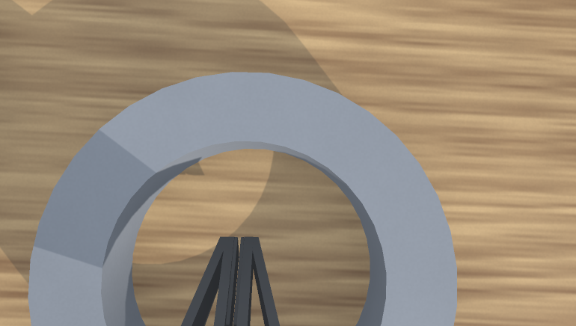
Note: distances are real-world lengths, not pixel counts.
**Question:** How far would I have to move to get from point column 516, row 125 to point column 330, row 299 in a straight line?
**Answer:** From point column 516, row 125 to point column 330, row 299 it is 0.083 m.

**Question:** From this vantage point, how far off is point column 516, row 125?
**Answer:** Relative to the camera, point column 516, row 125 sits at a depth of 0.148 m.

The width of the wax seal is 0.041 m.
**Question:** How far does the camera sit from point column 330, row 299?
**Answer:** The depth of point column 330, row 299 is 0.145 m.

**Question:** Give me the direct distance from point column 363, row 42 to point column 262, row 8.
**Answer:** Going straight from point column 363, row 42 to point column 262, row 8 covers 0.035 m.

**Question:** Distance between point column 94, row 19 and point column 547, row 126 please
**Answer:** Between point column 94, row 19 and point column 547, row 126, the distance is 0.153 m.

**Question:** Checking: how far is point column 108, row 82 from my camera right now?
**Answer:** The camera sees point column 108, row 82 at a depth of 0.149 m.

